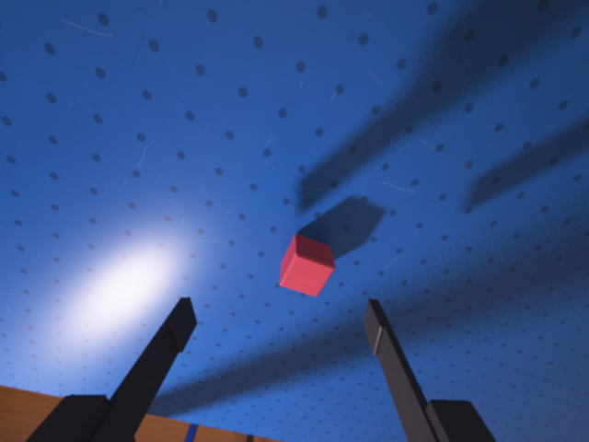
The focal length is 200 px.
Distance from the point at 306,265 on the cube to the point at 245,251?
About 0.056 meters, straight-line.
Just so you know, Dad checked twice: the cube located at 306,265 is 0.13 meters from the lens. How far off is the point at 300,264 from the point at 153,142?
I get 0.12 meters.
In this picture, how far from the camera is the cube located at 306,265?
0.13 meters from the camera.
